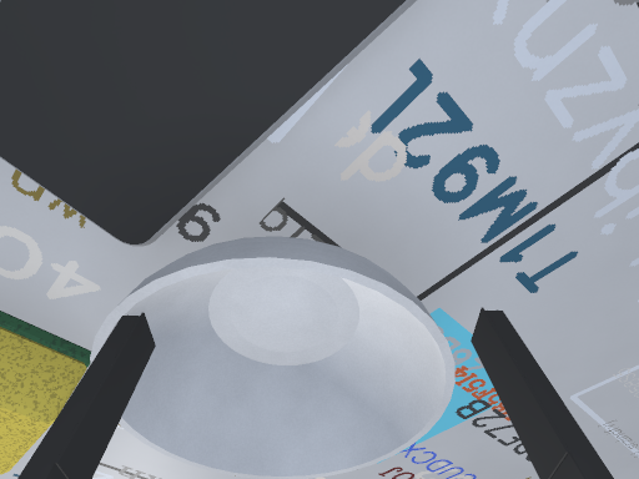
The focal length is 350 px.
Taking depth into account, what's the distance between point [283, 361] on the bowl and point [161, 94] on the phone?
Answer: about 12.3 centimetres
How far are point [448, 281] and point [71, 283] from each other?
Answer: about 15.6 centimetres
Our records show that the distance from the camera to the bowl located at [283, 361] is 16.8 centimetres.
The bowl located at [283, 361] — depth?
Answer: 16.8 centimetres
